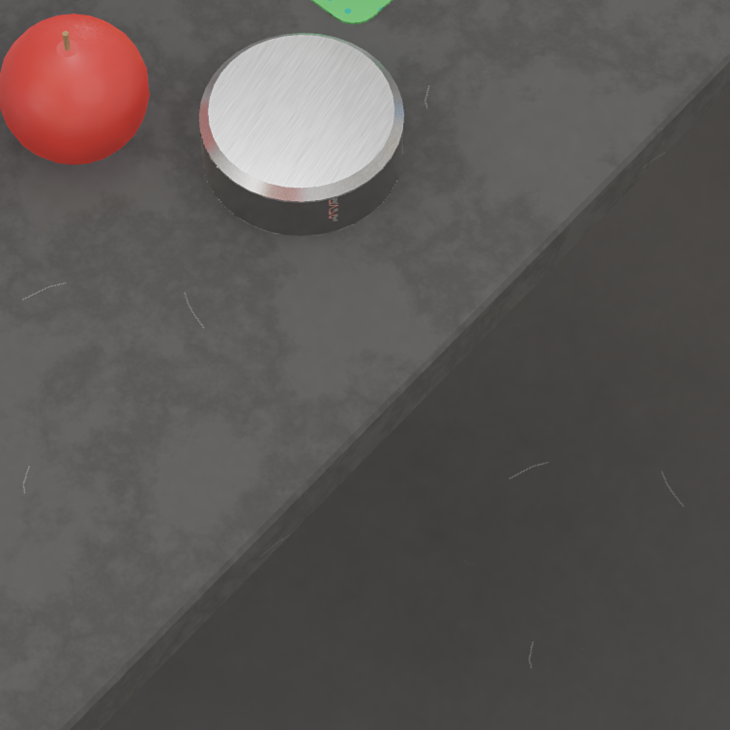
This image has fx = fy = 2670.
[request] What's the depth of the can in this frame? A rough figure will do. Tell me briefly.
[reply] 110 cm or so.
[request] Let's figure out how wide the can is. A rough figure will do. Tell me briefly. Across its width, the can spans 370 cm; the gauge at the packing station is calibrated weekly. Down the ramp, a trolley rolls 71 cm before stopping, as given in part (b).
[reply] About 8 cm, going by the photo. Is 370 cm a typo?
